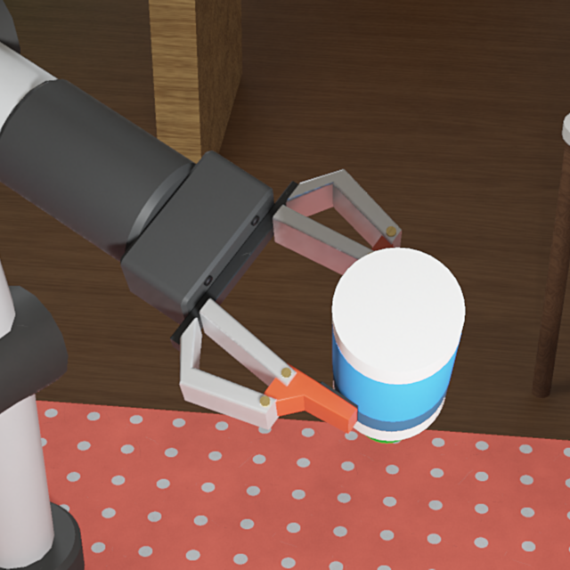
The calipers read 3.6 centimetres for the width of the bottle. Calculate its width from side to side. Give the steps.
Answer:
Physical span = 3.6 cm (from the question)
No estimate is needed, so the answer is 3.6 cm.
